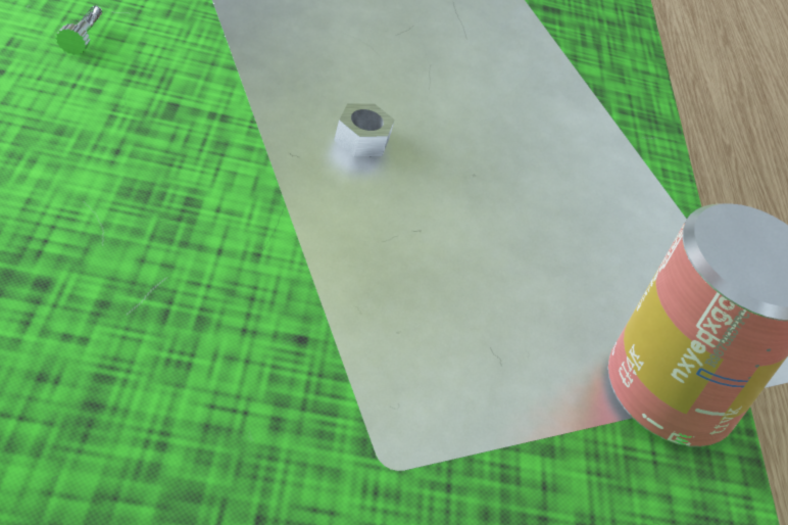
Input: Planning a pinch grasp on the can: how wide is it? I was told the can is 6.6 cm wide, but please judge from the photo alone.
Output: roughly 7 cm
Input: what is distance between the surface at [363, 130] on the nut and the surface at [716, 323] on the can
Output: roughly 25.2 cm
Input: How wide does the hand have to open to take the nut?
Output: roughly 3.2 cm
